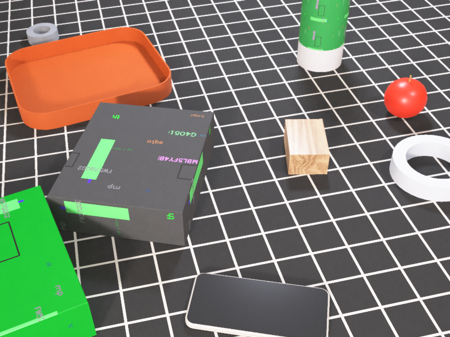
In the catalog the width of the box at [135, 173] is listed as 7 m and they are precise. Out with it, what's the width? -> About 7in, going by the photo. Is 7 m a typo?
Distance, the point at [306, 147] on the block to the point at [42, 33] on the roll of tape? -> It comes to 22.6in.
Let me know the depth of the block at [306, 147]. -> 31.1in or so.
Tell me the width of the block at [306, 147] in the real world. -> 2.3in
